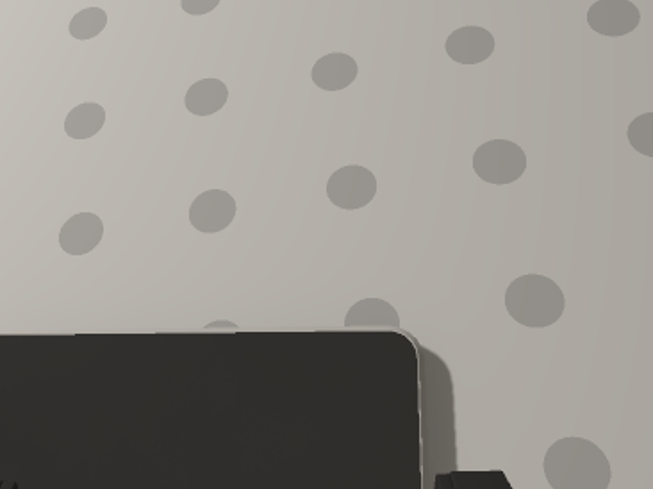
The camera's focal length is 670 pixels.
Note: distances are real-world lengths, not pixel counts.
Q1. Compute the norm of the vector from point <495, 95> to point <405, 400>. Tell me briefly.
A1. Just about 10.7 cm.

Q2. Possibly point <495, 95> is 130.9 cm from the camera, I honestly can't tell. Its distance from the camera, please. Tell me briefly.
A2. Approximately 22.6 cm.

